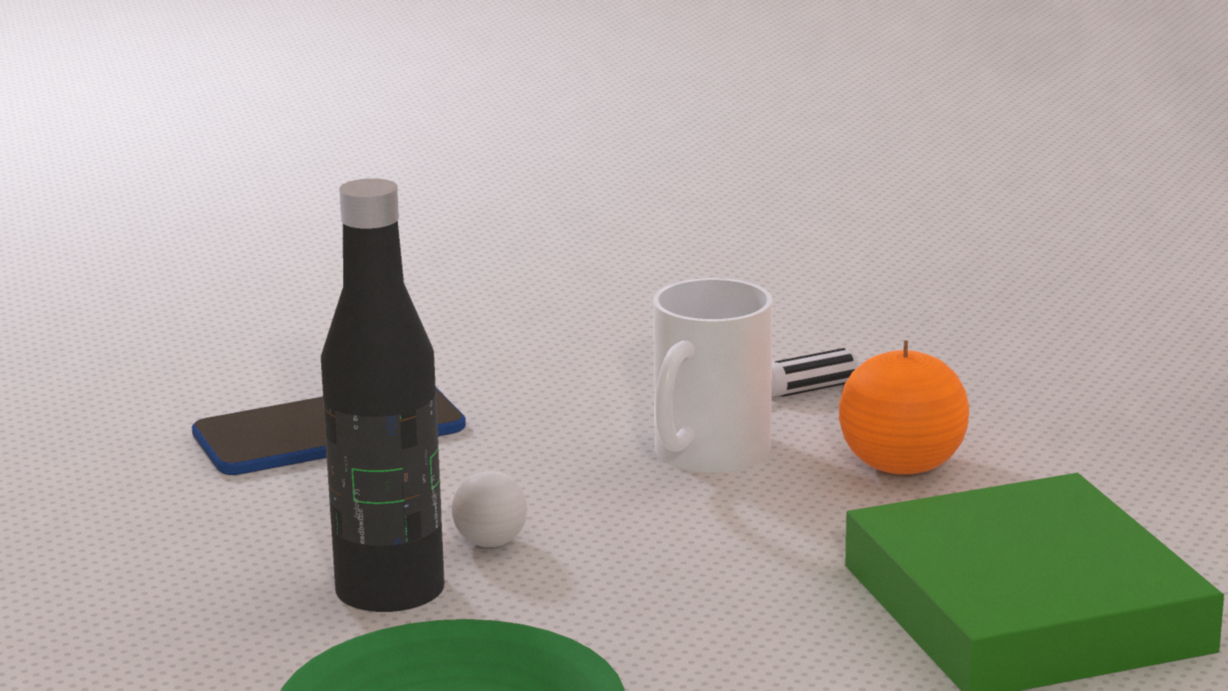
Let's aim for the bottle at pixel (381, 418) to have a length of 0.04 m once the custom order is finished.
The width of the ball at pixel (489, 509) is 0.04 m.
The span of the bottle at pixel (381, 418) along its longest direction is 0.24 m.
